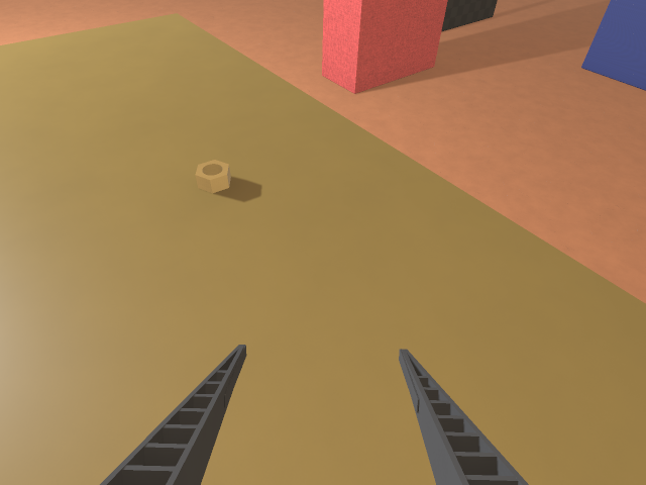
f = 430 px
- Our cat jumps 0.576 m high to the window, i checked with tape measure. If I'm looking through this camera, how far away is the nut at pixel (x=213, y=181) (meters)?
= 0.35
